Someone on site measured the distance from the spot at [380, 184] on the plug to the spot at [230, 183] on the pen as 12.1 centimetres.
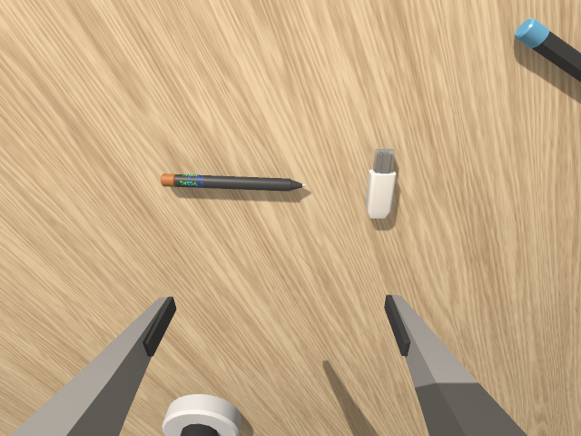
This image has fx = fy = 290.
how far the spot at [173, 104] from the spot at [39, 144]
~11.9 centimetres

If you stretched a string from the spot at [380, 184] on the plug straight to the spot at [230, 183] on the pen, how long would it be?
12.1 centimetres

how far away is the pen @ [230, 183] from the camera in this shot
~23.5 centimetres

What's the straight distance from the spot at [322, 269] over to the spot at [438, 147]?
~14.8 centimetres

